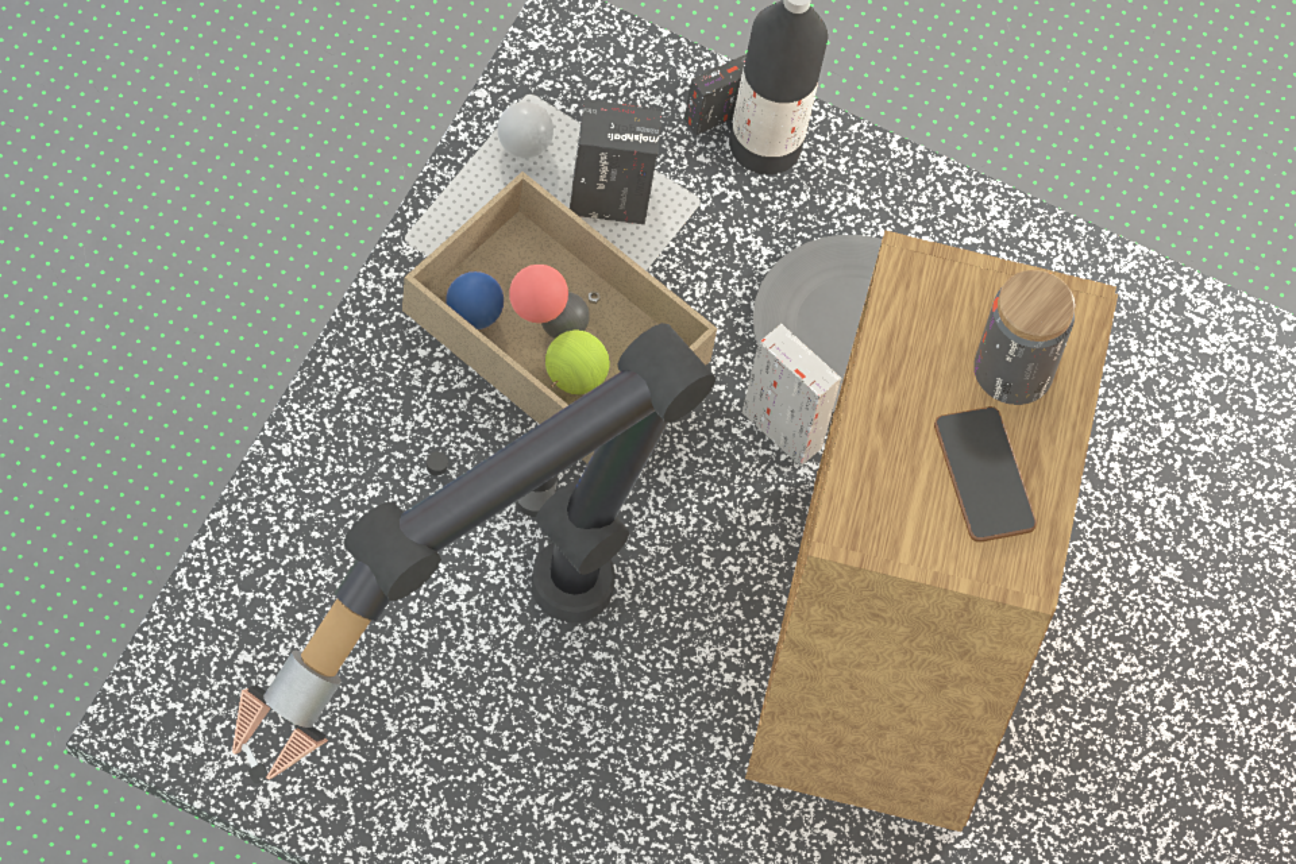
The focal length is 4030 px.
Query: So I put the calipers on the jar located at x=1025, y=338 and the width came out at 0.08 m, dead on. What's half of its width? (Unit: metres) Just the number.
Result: 0.04
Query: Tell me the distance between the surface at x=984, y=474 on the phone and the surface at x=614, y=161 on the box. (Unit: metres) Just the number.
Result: 0.82
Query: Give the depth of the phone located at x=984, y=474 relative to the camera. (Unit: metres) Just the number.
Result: 4.03
